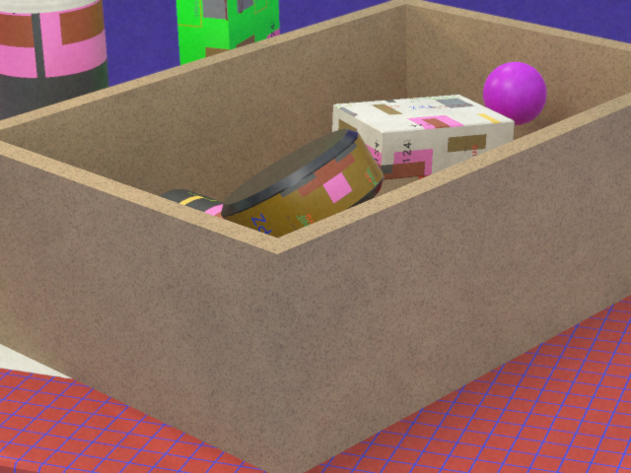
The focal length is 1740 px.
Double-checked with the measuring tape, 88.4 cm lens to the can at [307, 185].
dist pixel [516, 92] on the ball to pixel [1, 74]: 32.9 cm
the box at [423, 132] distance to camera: 98 cm
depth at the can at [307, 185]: 88.4 cm
